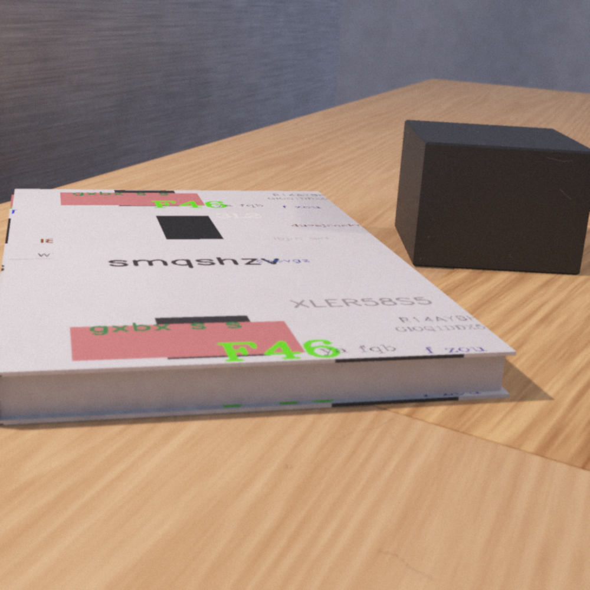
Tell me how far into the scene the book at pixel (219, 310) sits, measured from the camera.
Roughly 24cm.
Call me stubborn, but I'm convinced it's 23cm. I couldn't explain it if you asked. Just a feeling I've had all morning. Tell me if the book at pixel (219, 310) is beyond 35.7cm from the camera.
No
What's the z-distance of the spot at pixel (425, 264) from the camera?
It's 33.3cm away.
